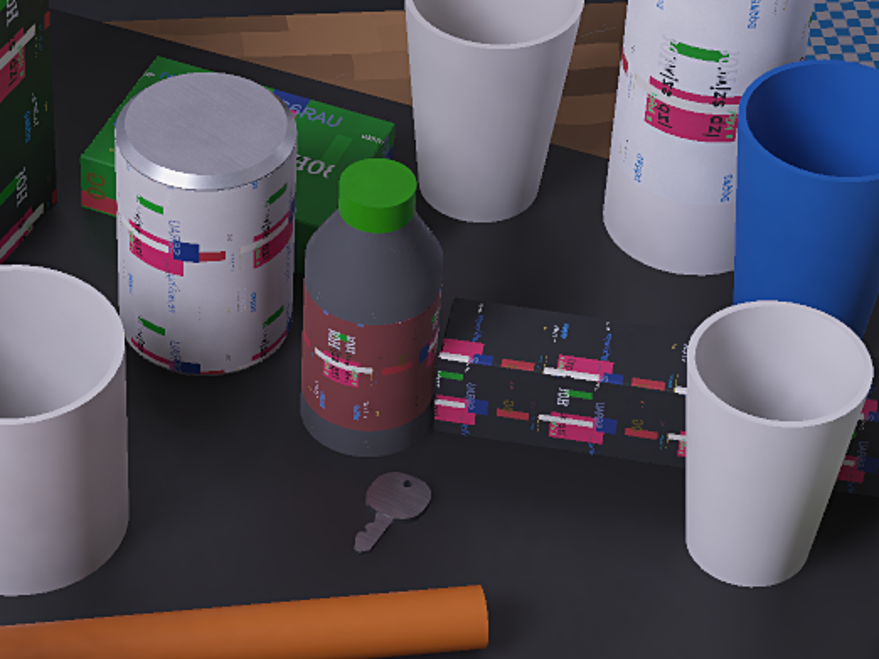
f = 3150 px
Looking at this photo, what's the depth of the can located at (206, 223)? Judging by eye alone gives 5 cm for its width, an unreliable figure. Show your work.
Actual size ~ 7.2 cm
Edges: (118, 224), (293, 224)
Apparent size = 293 - 118 = 175 px
Distance = focal length * actual size / apparent size = 3150 * 7.2 / 175 = 129.6 cm
